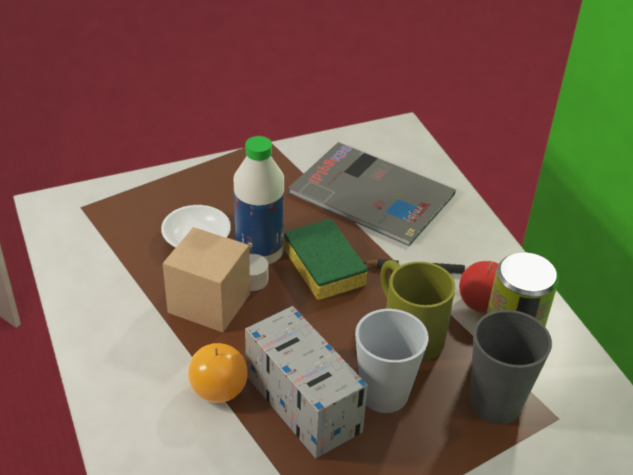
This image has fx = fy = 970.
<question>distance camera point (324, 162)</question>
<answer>Approx. 53.5 inches.</answer>
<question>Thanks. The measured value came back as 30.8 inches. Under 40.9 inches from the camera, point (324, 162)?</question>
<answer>Yep.</answer>
